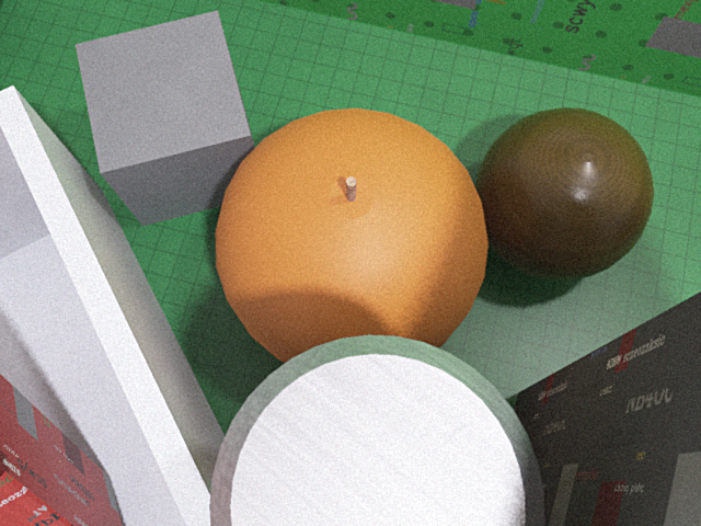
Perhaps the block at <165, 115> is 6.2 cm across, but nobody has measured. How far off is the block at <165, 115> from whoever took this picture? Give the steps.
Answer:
Actual size ≈ 4.8 cm
Edge pixels: (93, 138), (242, 103)
Size in the image = √((242 - 93)² + (138 - 103)²) = 153 px
Focal length ≈ 720 px
Distance from the camera = focal length × actual size / size in the image = 720 × 4.8 / 153 = 22.6 cm
